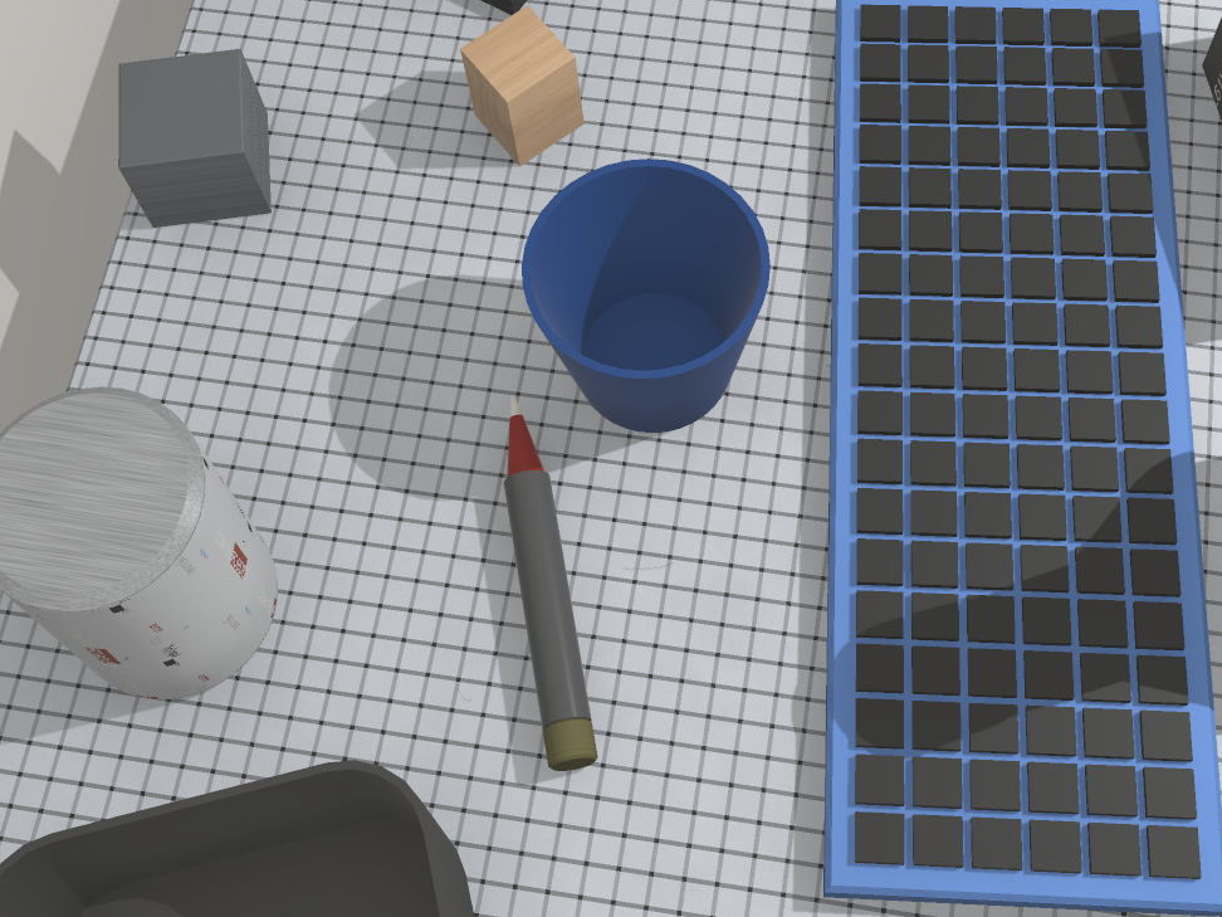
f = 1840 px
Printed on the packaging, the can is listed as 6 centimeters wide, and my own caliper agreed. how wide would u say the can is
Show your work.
Real span = 6.0 cm (your figure)
So the width is 6.0 cm.
